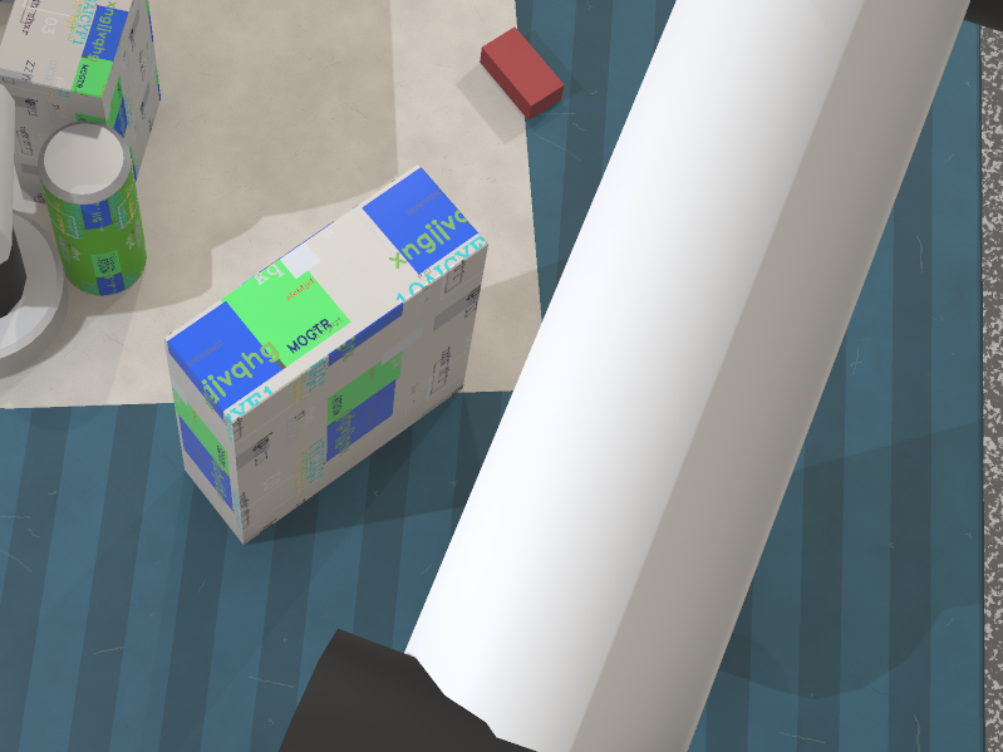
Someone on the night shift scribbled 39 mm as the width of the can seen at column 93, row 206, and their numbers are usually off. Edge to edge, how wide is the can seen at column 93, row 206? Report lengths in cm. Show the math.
Distance from the camera ≈ 125.0 cm
Edges: (50, 219), (137, 197)
Apparent size = √((137 - 50)² + (219 - 197)²) = 90 px
Focal length ≈ 2180 px
True size = distance from the camera × apparent size / focal length = 125.0 × 90 / 2180 = 5.2 cm
